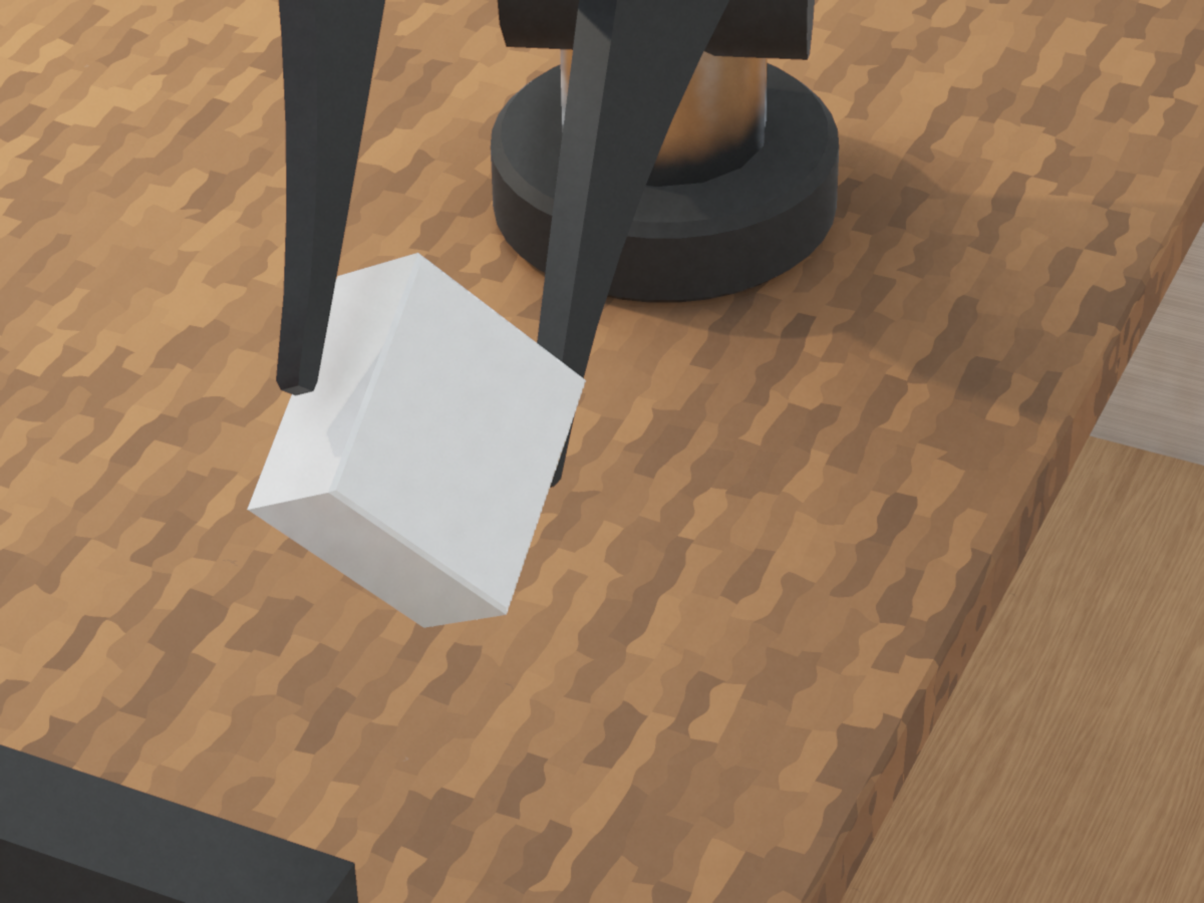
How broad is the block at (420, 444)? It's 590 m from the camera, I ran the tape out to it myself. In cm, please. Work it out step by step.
590 m can't be right, so I'll go by the picture.
Depth ≈ 58.9 cm
Edges: (301, 394), (547, 489)
Apparent span = √((547 − 301)² + (489 − 394)²) = 264 px
Focal length ≈ 3110 px
Real span = depth × apparent span ÷ focal length = 58.9 × 264 ÷ 3110 = 5.0 cm
